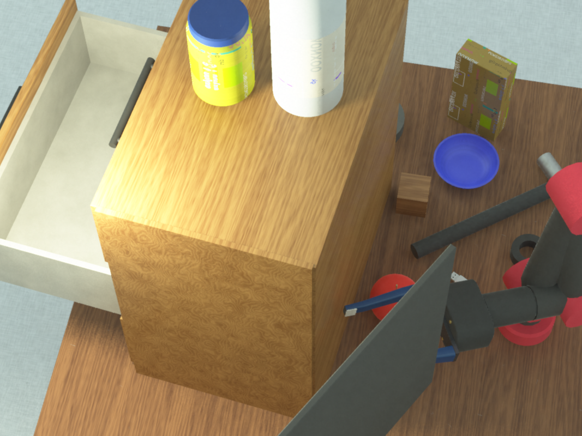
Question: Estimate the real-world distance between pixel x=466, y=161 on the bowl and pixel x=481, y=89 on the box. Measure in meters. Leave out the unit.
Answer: 0.13

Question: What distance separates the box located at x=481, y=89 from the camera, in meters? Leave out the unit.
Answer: 2.19

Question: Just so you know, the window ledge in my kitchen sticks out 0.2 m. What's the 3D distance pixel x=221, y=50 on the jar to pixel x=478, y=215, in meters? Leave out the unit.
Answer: 0.67

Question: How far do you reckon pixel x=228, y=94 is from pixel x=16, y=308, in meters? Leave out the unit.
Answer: 1.3

